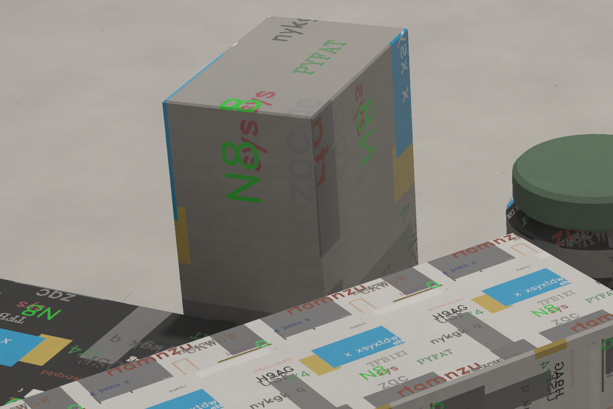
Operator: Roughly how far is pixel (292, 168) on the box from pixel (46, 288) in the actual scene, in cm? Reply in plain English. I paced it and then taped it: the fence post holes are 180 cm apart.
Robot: Just about 13.8 cm.
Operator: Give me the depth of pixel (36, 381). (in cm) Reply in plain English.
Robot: 78.1 cm, roughly.
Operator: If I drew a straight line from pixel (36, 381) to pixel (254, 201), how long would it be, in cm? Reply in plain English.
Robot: Approximately 10.8 cm.
